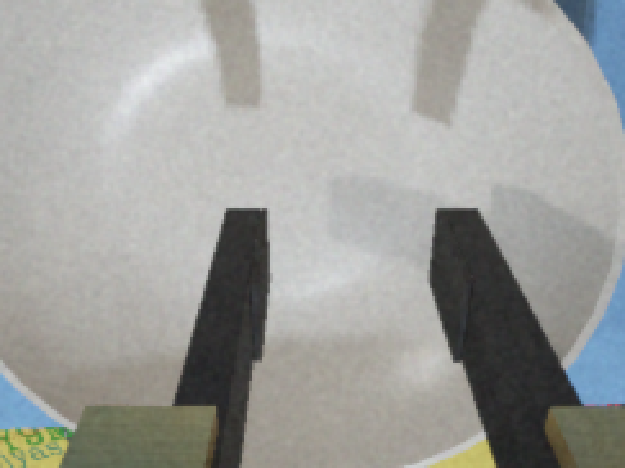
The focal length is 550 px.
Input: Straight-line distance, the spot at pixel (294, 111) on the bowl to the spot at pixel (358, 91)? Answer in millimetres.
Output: 19
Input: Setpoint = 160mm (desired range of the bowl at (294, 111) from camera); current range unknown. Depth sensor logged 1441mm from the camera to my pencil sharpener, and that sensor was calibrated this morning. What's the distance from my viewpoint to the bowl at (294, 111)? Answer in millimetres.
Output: 156
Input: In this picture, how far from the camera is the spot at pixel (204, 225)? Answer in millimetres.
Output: 177
